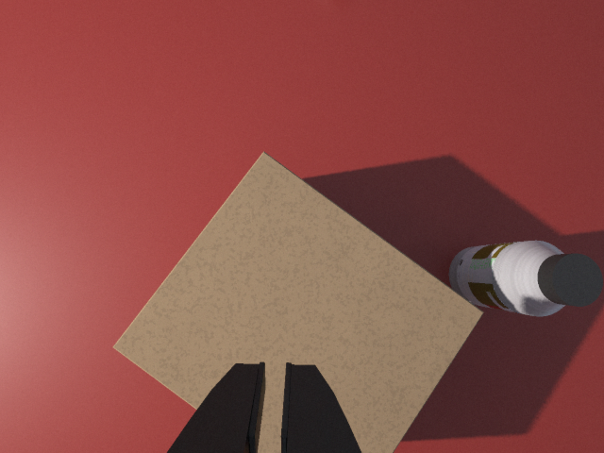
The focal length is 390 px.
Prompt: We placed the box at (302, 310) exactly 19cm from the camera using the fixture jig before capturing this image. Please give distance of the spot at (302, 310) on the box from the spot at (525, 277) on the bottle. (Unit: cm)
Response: Approx. 11cm.

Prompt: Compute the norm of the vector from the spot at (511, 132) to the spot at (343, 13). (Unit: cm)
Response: Approx. 15cm.

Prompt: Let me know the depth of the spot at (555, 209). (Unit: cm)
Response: Approx. 29cm.

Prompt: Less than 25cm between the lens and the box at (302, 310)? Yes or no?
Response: Yes.

